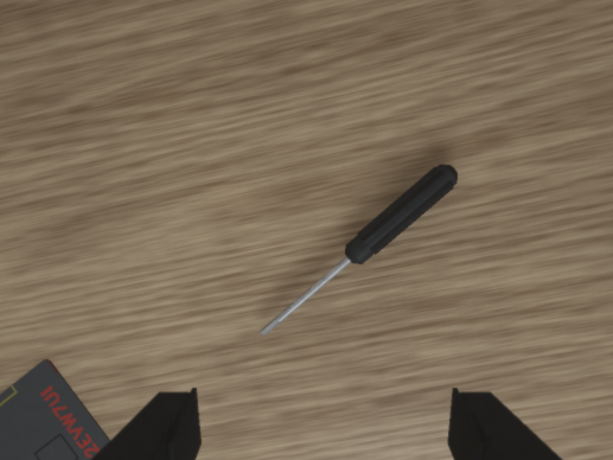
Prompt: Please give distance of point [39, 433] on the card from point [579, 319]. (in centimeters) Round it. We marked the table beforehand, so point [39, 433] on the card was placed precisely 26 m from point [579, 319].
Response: Roughly 26 cm. The 26 m figure must have the wrong number or unit.

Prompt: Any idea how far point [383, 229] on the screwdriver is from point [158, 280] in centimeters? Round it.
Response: Around 11 cm.

